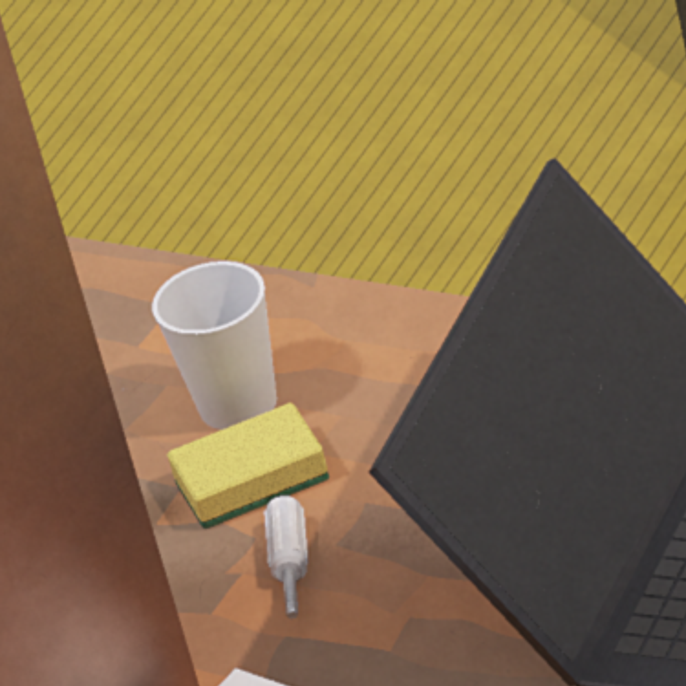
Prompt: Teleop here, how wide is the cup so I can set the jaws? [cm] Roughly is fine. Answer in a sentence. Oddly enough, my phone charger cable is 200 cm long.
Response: My estimate is 7 cm.

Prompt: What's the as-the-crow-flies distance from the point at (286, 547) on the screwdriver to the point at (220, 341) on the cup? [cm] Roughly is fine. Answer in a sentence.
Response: That's roughly 17 cm.

